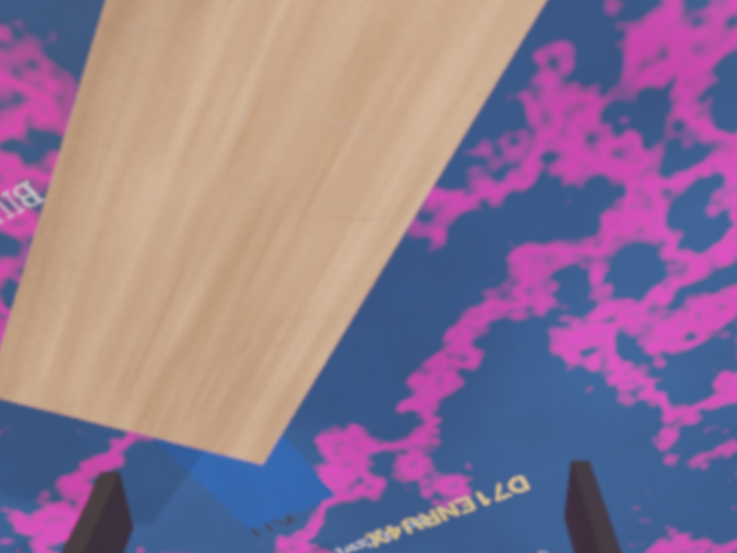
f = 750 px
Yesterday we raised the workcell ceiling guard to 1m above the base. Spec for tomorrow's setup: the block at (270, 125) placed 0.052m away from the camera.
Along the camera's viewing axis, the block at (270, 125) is 0.101m out.
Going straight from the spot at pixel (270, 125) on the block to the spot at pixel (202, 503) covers 0.121m.
